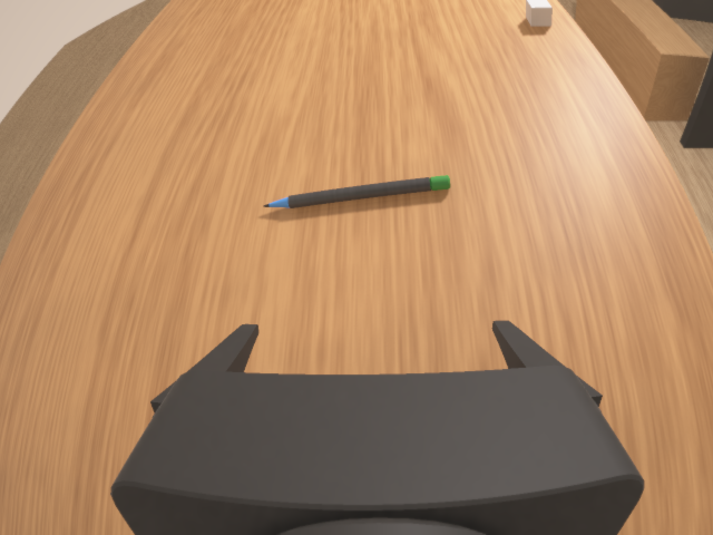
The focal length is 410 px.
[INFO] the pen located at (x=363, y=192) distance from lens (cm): 24
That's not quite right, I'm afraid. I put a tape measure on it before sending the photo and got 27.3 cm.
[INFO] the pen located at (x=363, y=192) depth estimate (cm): 27.3
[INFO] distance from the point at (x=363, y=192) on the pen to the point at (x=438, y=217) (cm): 5.3
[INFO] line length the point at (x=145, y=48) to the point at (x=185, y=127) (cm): 36
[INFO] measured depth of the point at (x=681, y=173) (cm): 118.9
